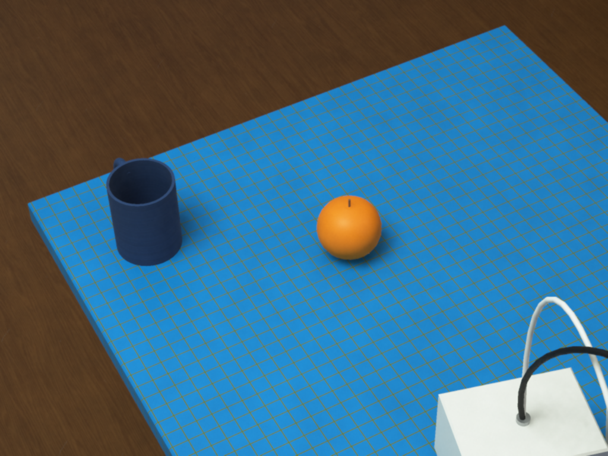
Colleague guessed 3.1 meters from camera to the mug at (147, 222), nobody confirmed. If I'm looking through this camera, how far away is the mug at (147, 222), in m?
1.44
